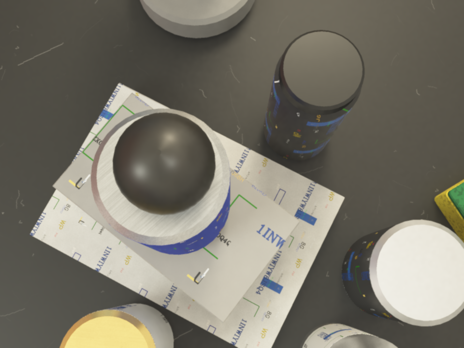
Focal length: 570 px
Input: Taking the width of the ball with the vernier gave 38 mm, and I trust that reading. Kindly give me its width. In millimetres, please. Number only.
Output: 38
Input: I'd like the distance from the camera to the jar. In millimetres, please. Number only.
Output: 300
